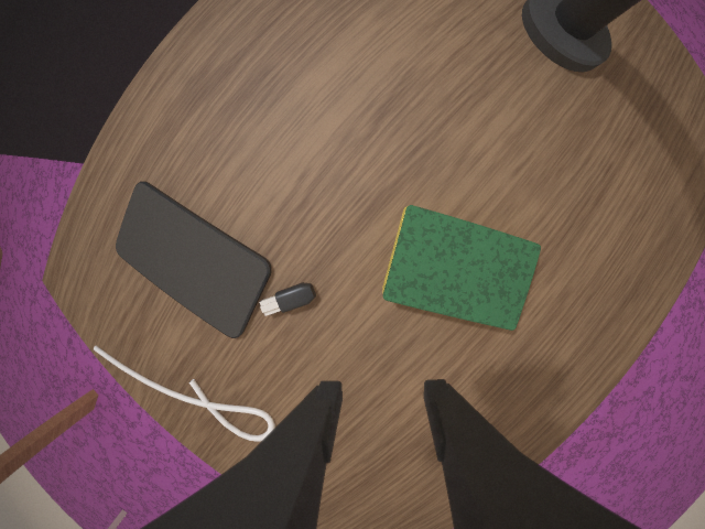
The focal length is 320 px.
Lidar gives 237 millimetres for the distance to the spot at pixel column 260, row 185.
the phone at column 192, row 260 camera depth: 242 millimetres
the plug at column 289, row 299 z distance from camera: 234 millimetres
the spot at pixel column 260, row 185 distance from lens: 237 millimetres
